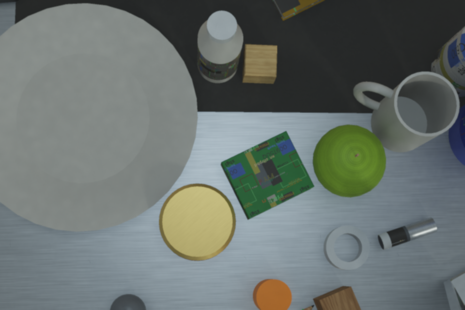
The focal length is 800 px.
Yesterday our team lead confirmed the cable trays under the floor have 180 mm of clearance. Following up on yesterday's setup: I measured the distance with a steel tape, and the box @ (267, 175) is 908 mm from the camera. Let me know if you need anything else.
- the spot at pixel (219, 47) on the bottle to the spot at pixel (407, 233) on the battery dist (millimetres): 304
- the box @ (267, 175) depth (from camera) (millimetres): 908
